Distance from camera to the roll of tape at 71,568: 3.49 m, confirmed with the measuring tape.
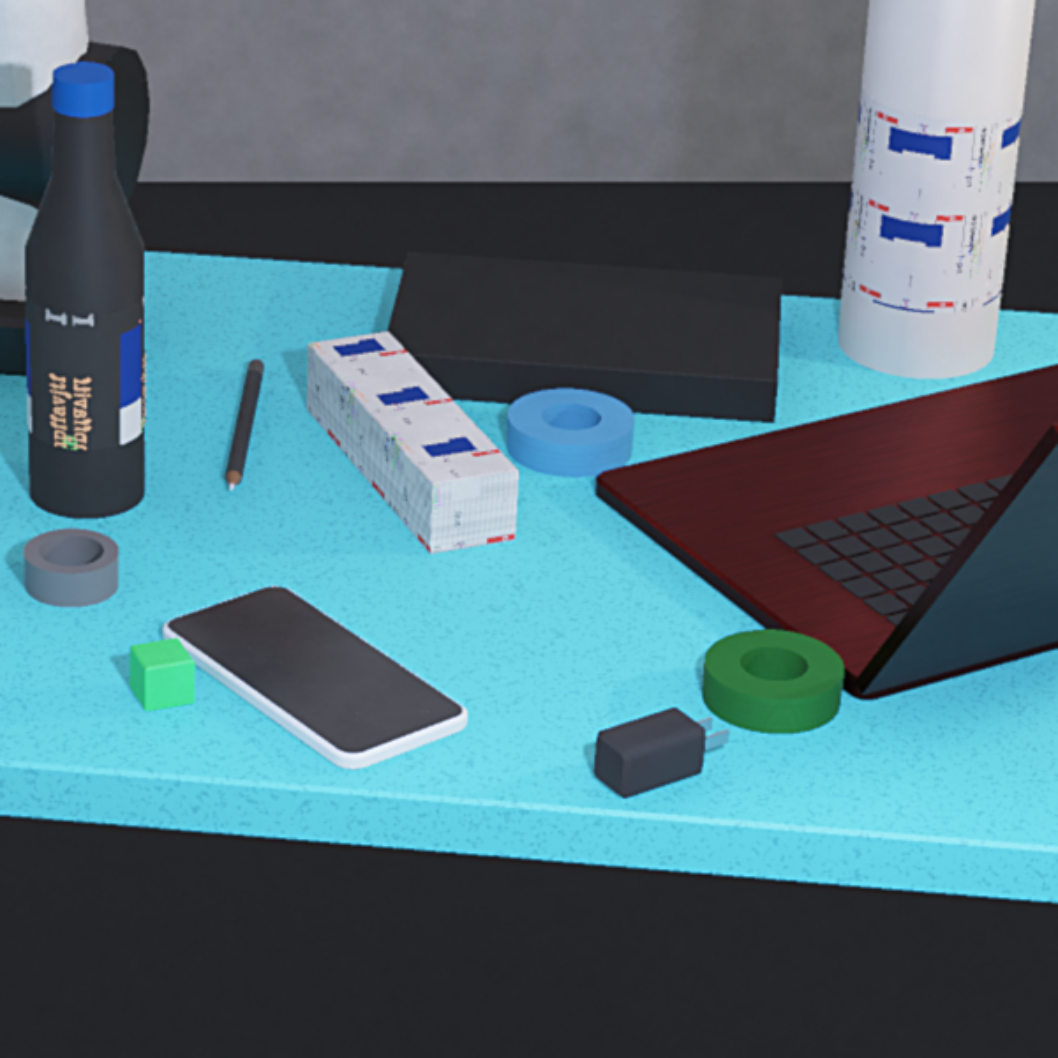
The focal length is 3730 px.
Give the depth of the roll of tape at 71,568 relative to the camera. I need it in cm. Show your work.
Distance from the camera = 349.0 cm (as stated)
So the depth is 349.0 cm.
